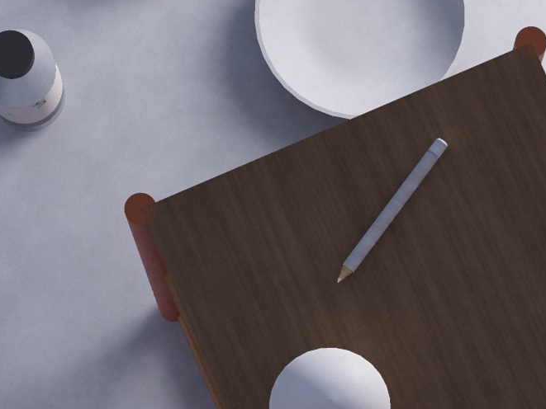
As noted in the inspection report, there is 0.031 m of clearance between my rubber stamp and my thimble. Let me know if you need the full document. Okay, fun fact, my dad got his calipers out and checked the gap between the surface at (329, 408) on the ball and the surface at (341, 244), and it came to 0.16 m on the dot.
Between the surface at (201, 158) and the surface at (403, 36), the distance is 0.22 m.
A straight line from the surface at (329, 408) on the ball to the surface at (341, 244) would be 0.16 m long.
